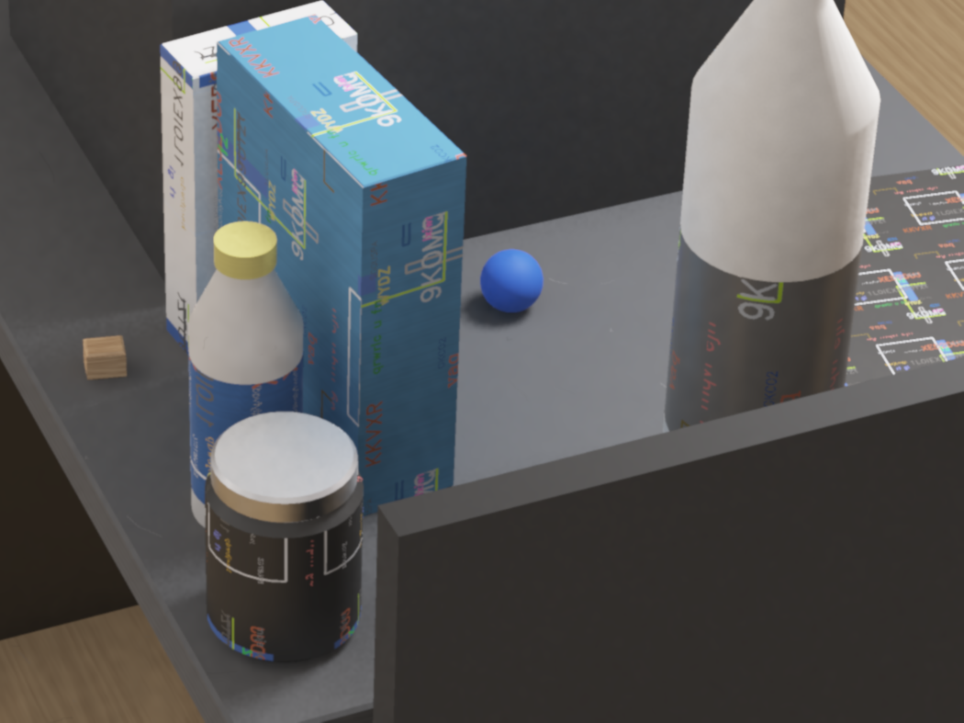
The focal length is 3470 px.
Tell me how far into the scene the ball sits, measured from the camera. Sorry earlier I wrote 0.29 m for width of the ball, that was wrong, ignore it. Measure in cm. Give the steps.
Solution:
True span: about 3.4 cm
Edges: (480, 281), (543, 281)
Span in the image = 543 - 480 = 63 px
Depth = focal length * true span / span in the image = 3470 * 3.4 / 63 = 187.3 cm
